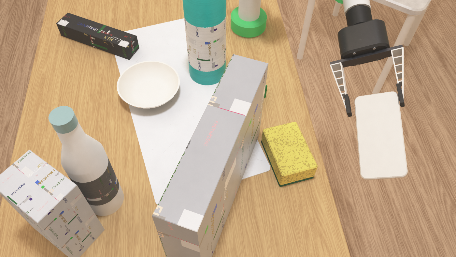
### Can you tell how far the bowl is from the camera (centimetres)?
~82 cm.

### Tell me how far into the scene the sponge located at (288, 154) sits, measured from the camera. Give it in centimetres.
~68.7 cm.

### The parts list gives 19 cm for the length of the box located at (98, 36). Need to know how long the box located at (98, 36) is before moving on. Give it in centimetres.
19 cm.

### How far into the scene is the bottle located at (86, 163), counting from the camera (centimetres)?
~55.6 cm.

